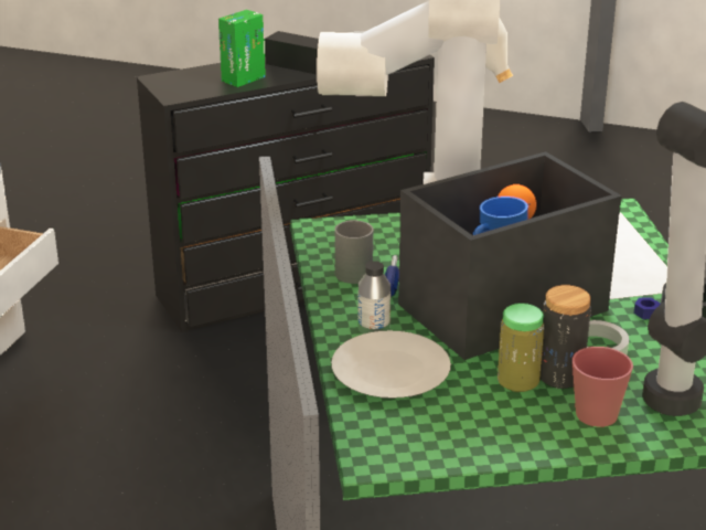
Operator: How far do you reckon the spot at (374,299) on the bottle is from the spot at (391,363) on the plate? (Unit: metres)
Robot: approx 0.11 metres
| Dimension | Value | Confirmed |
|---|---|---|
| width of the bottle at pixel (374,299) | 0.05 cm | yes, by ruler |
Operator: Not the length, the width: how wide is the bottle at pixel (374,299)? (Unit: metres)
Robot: That 0.05 cm doesn't fit this picture. I'd estimate 0.05 metres.
